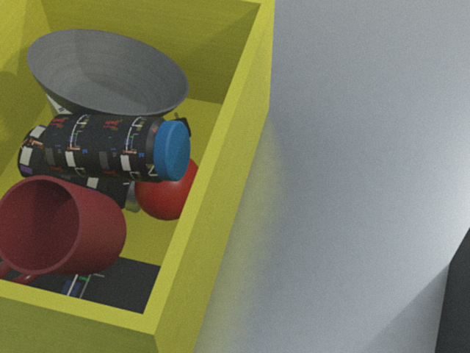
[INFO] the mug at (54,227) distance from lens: 529 mm
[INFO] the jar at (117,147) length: 139 mm
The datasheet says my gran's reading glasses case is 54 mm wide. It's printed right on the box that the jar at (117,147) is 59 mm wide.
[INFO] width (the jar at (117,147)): 59 mm
